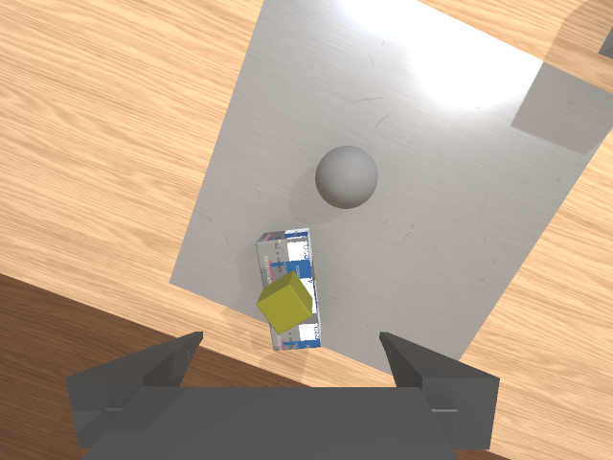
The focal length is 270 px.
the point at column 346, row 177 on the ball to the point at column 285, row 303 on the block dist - 8.6 centimetres
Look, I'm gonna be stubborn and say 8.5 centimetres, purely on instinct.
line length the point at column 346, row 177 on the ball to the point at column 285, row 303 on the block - 8.6 centimetres
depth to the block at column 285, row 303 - 16.7 centimetres
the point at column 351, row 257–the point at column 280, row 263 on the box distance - 6.3 centimetres
